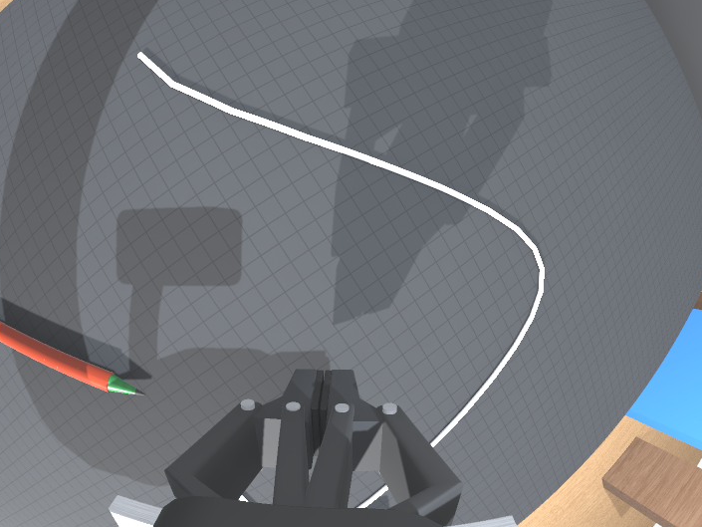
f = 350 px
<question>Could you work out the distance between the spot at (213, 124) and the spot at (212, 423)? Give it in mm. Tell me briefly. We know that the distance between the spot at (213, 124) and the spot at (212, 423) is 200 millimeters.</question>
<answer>The stated value is 200 millimeters.</answer>
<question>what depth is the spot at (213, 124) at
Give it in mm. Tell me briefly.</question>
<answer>The depth is 197 millimeters.</answer>
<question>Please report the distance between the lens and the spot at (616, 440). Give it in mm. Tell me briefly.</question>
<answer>Depth: 1976 millimeters.</answer>
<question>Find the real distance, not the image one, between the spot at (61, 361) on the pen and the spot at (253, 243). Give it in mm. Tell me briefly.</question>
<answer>Straight line: 161 millimeters.</answer>
